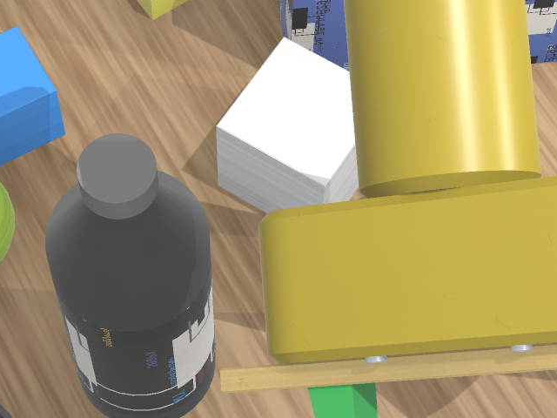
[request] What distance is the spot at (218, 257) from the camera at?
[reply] ~0.775m
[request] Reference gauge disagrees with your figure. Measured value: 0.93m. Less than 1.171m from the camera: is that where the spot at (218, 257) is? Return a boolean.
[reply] true
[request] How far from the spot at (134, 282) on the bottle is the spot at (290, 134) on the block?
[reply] ~0.191m
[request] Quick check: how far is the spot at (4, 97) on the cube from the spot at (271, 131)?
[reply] ~0.163m
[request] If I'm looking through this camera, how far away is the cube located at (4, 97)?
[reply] ~0.917m
